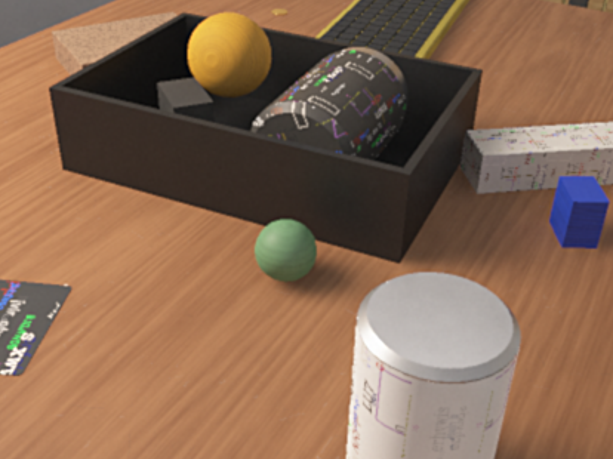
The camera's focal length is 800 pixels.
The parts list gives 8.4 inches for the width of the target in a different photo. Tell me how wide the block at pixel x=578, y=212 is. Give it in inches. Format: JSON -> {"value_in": 1.6}
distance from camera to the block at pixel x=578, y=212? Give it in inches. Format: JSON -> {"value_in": 23}
